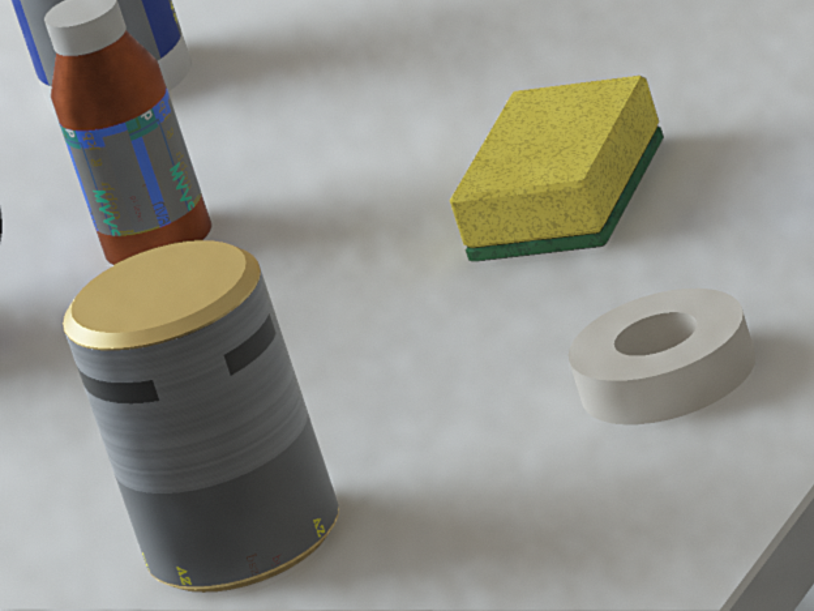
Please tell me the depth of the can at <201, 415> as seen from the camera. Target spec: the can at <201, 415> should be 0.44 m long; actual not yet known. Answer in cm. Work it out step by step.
True size: about 12.7 cm
Edges: (146, 251), (256, 582)
Apparent size = sqrt((256 - 146)^2 + (582 - 251)^2) = 349 px
Focal length: about 6870 px
Distance from the camera = focal length * true size / apparent size = 6870 * 12.7 / 349 = 250.0 cm
